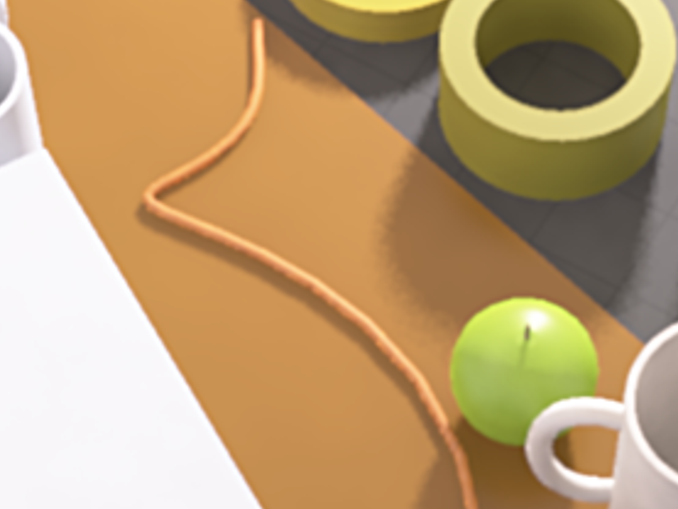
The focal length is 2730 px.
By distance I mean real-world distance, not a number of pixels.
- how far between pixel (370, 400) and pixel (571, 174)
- About 5.5 inches, straight-line.
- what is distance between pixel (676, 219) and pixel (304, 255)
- About 6.7 inches, straight-line.
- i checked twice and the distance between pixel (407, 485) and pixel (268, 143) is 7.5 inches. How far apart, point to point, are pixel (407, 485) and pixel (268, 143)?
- 7.5 inches
